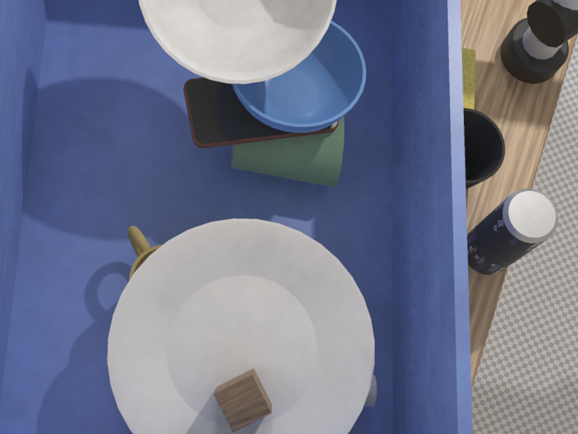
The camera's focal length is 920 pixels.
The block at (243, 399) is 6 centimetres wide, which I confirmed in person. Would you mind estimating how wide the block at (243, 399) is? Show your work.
Real span ≈ 6.0 cm (given)
Answer: 6.0 cm
